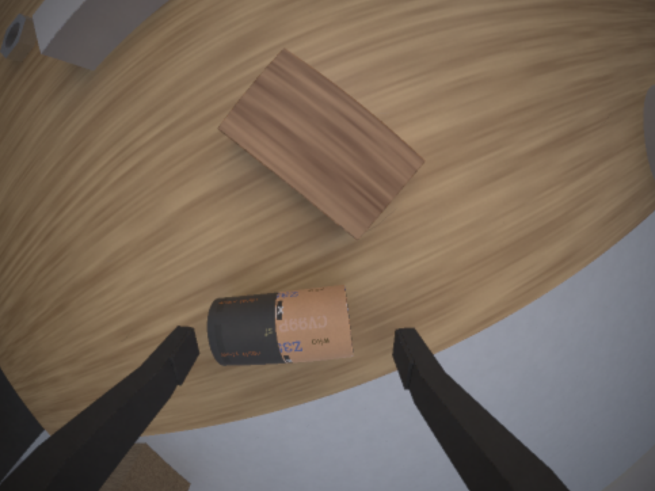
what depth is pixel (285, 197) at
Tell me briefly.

13.4 cm or so.

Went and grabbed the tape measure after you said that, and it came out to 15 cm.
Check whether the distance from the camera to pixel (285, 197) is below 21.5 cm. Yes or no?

yes

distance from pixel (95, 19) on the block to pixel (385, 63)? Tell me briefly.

Straight line: 16.3 cm.

